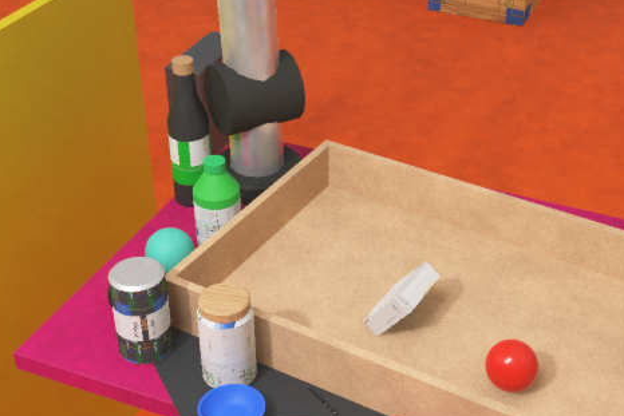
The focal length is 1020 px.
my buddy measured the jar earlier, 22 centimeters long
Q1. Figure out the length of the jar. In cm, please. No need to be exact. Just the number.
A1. 22

